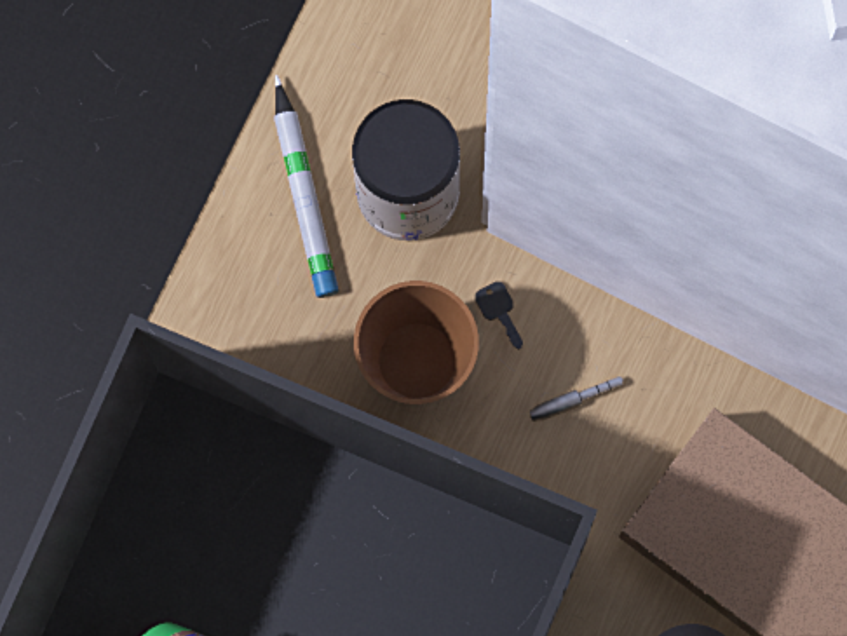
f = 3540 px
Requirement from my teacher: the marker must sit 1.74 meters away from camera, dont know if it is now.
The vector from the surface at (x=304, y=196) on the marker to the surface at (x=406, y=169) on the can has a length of 0.13 meters.
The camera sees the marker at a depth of 2.27 meters.
